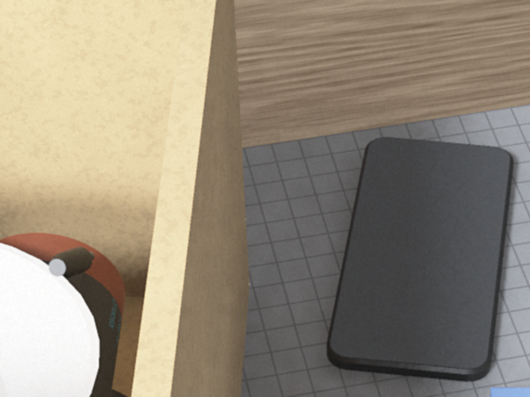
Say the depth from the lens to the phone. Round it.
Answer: 0.92 m
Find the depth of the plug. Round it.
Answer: 0.73 m
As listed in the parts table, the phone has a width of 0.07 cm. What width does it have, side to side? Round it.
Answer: It looks closer to 0.07 m, so I'd double-check that 0.07 cm.
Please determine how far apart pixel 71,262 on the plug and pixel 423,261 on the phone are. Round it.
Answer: 0.24 m
